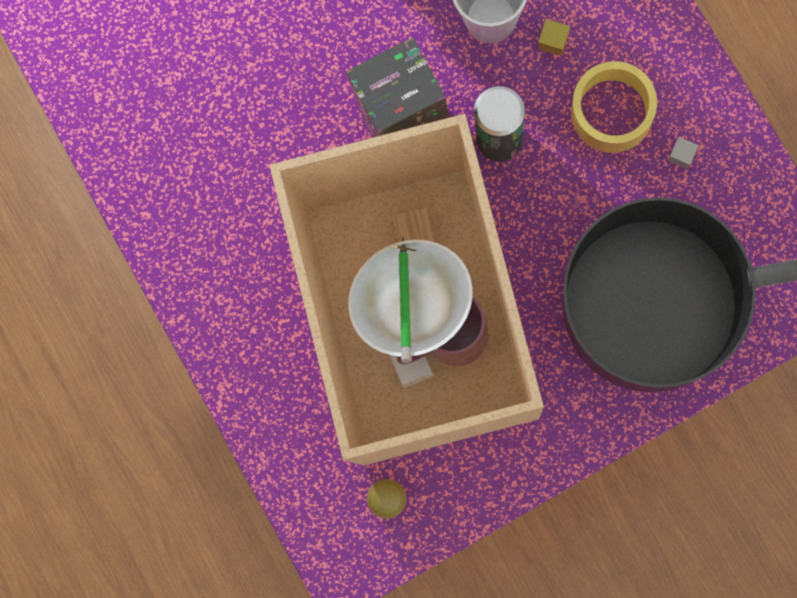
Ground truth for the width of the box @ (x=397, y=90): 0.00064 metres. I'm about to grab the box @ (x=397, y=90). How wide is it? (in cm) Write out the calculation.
0.00064 metres can't be right, so I'll go by the picture.
Depth ≈ 158.4 cm
Edge pixels: (361, 113), (433, 75)
Apparent size = √((433 − 361)² + (113 − 75)²) = 81 px
Focal length ≈ 1570 px
True size = depth × apparent size ÷ focal length = 158.4 × 81 ÷ 1570 = 8.2 cm
